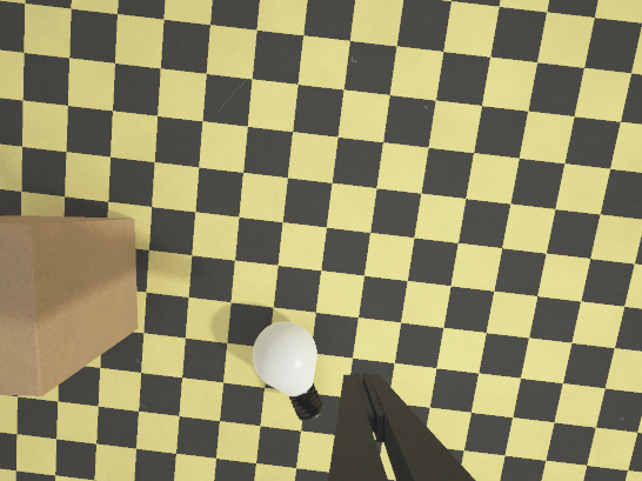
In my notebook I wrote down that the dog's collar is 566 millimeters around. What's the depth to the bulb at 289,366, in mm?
171
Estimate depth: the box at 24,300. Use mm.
121
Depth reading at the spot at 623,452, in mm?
225
